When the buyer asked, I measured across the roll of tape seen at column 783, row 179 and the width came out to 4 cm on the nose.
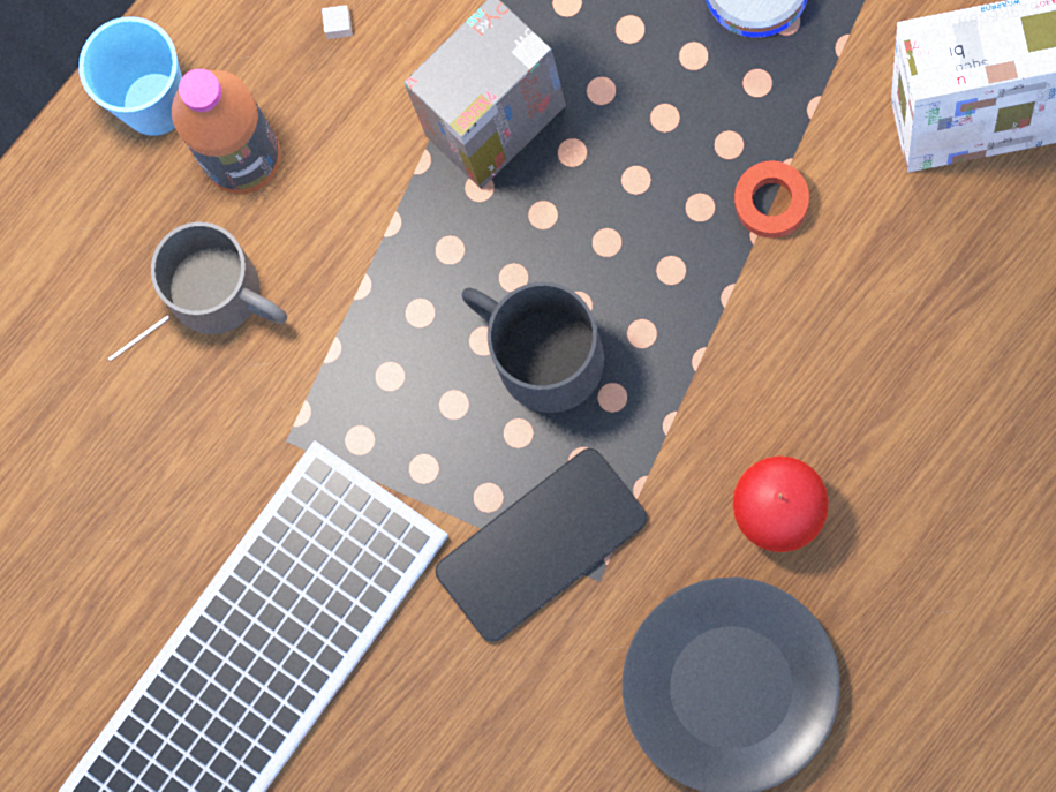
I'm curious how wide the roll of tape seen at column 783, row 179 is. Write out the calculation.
Real size ≈ 4.0 cm (given)
No estimate is needed, so the answer is 4.0 cm.
